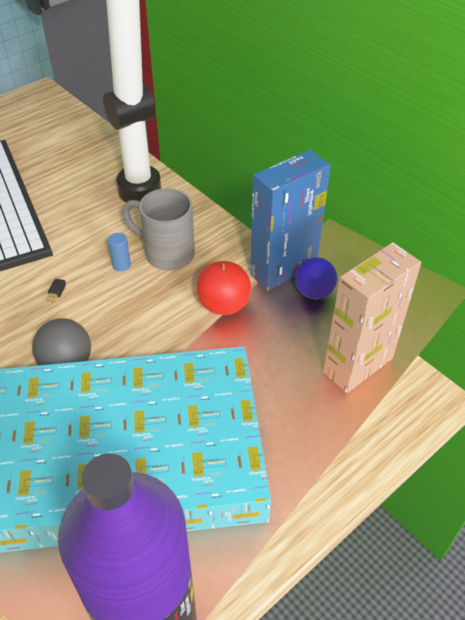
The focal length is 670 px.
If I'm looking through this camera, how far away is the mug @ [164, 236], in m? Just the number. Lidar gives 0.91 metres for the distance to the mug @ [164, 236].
0.91

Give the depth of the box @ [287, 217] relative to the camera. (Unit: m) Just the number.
0.85

